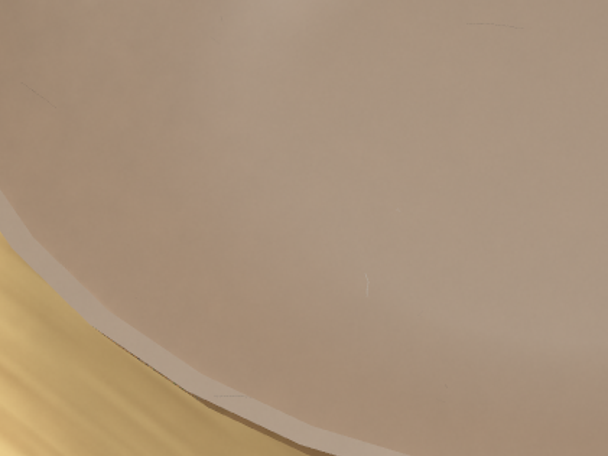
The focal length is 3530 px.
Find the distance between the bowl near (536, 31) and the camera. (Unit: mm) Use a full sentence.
In camera coordinates, the bowl near (536, 31) has a depth of 488mm.
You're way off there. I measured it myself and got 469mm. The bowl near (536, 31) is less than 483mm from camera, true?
yes
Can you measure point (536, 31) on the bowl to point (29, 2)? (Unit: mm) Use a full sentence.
The vector from point (536, 31) on the bowl to point (29, 2) has a length of 69mm.
